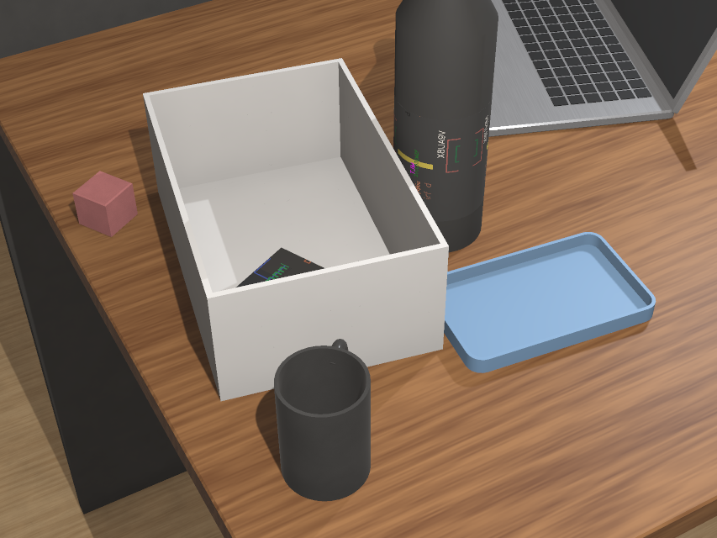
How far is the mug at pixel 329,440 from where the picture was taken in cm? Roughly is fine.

86

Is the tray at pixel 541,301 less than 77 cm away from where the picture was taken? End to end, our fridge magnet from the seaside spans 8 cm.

nope

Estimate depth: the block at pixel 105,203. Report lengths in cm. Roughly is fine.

111

